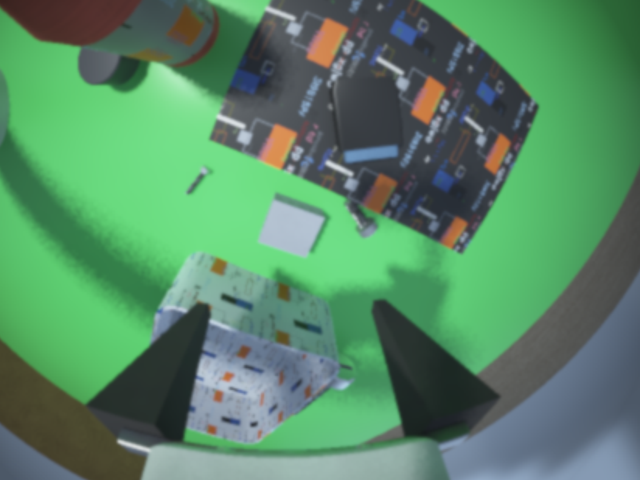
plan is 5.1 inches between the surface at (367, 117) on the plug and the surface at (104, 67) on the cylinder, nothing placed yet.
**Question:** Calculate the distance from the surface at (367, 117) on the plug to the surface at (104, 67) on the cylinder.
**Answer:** About 6.3 inches apart.

